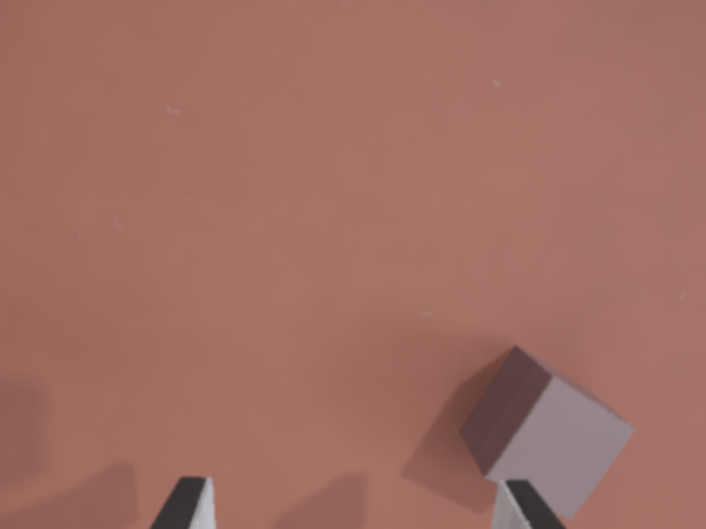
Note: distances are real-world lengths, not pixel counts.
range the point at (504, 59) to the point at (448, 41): 1.7 cm
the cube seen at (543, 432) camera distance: 14.4 cm
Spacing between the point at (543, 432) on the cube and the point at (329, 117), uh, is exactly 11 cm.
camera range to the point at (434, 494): 19.4 cm
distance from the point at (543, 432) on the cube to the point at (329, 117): 11 cm
